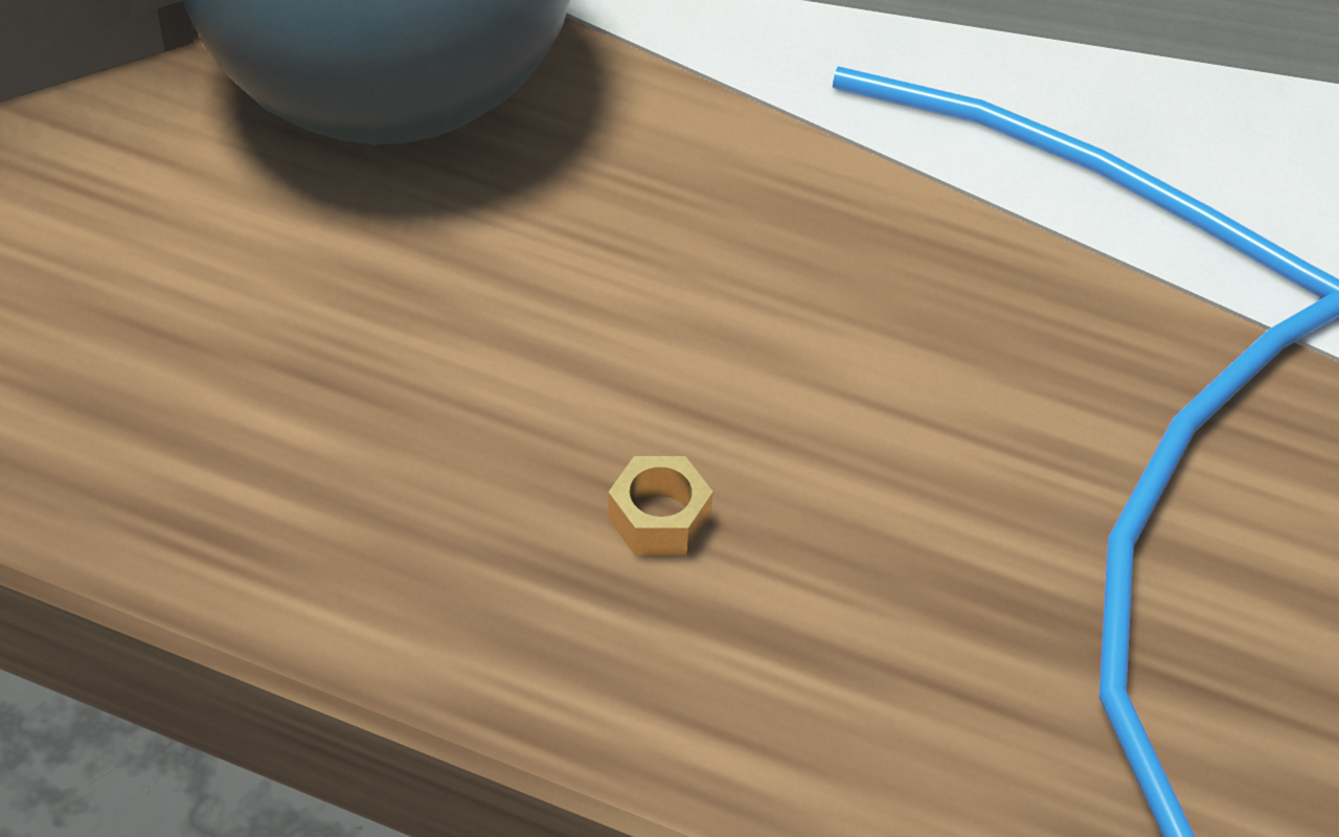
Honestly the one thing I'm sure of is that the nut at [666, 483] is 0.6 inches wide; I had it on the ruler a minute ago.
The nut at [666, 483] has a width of 0.6 inches.
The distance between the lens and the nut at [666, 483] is 13.9 inches.
